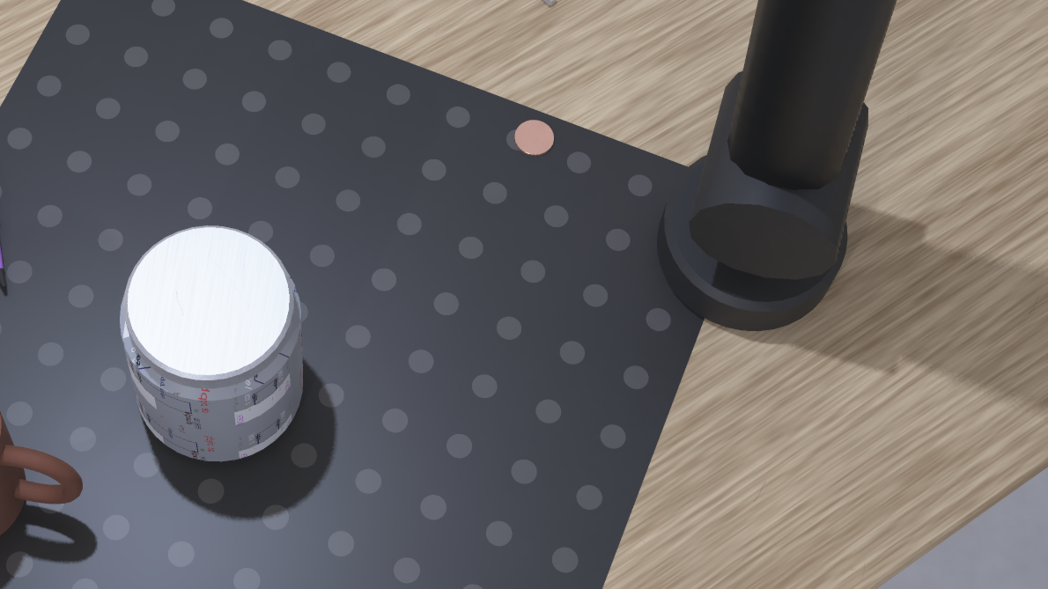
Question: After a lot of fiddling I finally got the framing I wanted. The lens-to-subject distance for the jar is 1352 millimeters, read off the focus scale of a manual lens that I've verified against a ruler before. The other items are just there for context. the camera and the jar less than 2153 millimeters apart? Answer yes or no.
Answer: yes

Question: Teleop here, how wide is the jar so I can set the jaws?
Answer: 119 millimeters

